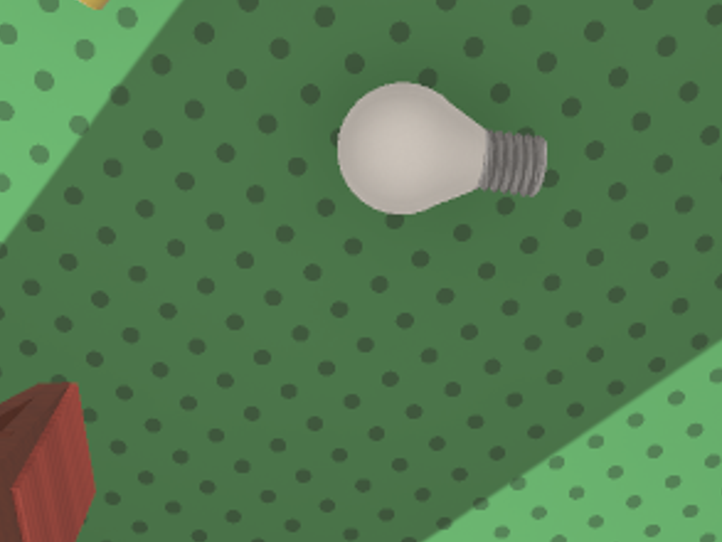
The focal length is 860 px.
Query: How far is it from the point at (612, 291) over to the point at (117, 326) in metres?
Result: 0.11 metres
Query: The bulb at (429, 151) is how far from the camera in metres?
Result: 0.155 metres
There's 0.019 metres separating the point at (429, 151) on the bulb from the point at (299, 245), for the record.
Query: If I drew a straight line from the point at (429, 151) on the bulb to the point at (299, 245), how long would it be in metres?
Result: 0.019 metres
